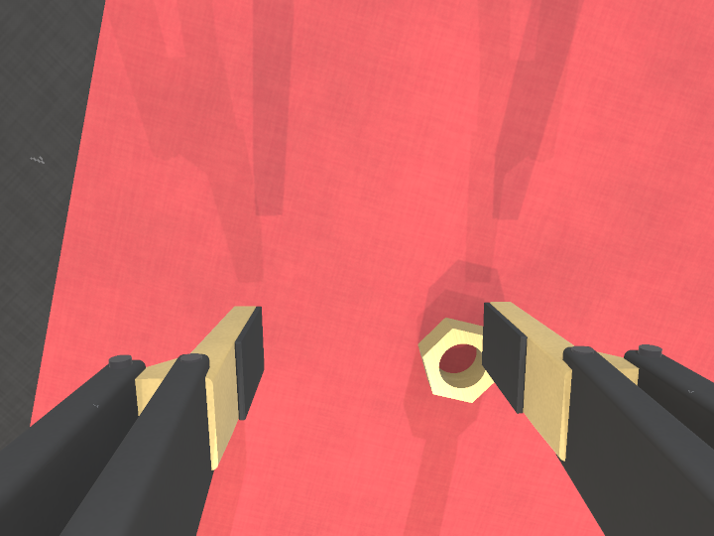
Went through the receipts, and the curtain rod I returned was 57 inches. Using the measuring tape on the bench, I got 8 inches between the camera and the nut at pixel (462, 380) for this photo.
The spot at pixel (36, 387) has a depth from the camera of 8.3 inches.
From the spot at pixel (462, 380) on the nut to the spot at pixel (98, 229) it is 6 inches.
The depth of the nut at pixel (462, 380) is 8 inches.
